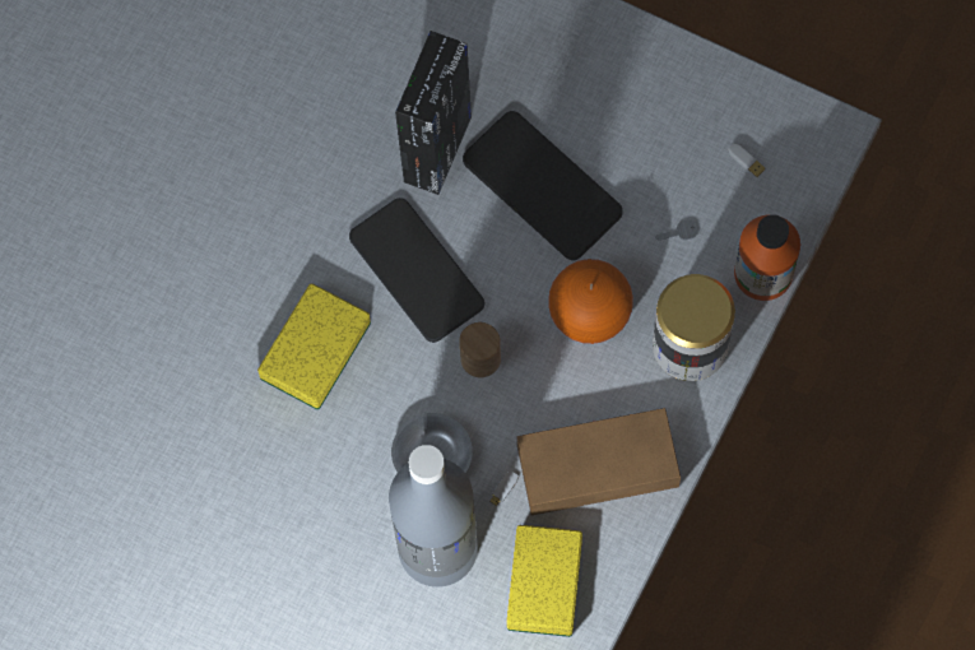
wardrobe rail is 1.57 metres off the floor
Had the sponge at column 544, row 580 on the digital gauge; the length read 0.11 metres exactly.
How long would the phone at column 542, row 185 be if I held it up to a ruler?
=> 0.17 metres end to end.
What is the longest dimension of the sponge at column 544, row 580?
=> 0.11 metres end to end.
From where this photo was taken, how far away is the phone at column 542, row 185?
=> That's 3.15 metres.
